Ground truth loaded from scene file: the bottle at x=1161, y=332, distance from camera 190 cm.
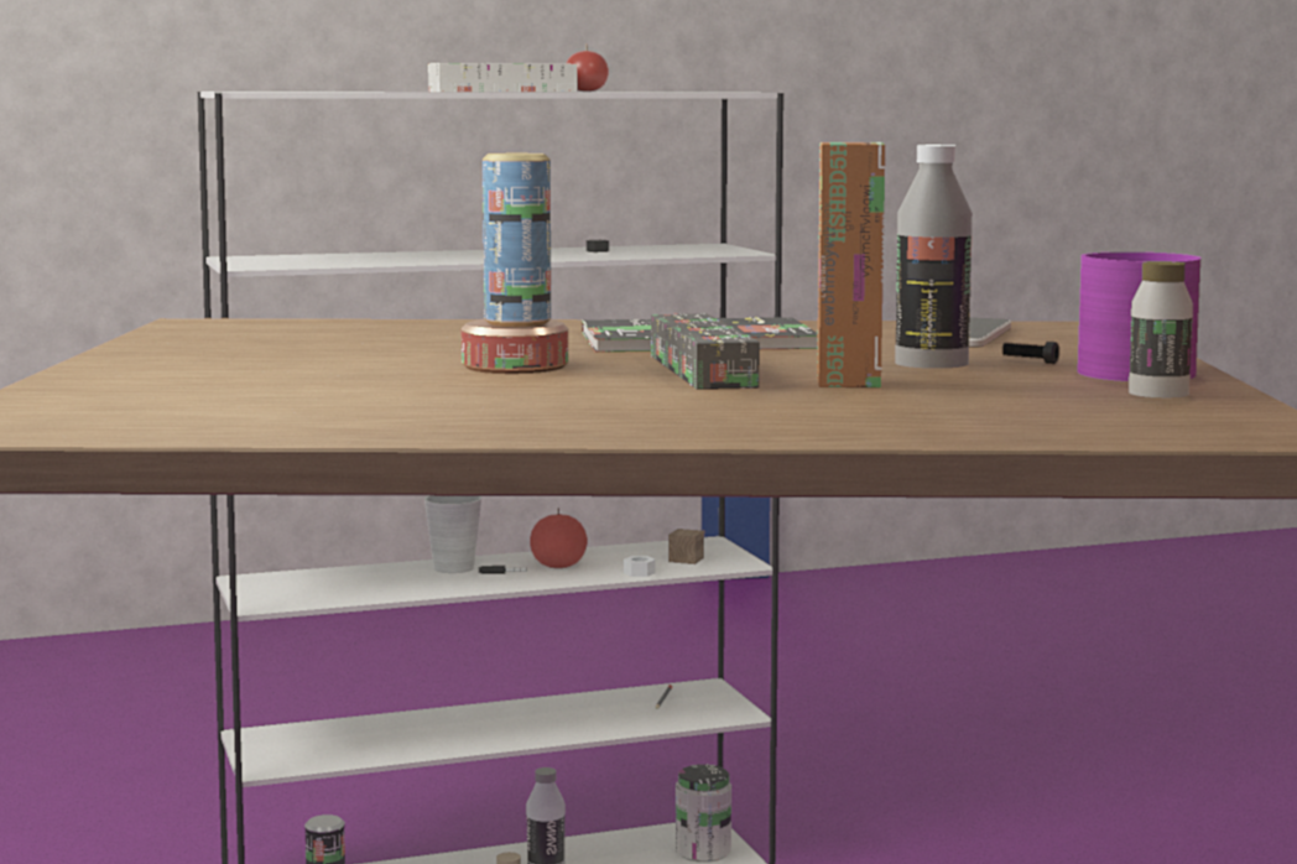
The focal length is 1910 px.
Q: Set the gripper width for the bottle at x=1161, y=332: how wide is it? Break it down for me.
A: Depth: about 190.0 cm (given)
Edge pixels: (1131, 328), (1190, 330)
Apparent span = sqrt((1190 - 1131)^2 + (330 - 328)^2) = 59 px
True span = depth * apparent span / focal length = 190.0 * 59 / 1910 = 5.9 cm
